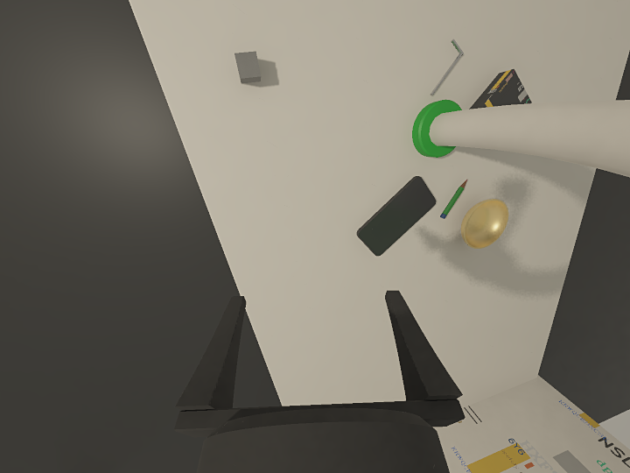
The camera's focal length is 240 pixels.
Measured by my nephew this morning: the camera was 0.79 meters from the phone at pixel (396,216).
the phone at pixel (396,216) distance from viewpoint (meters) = 0.79
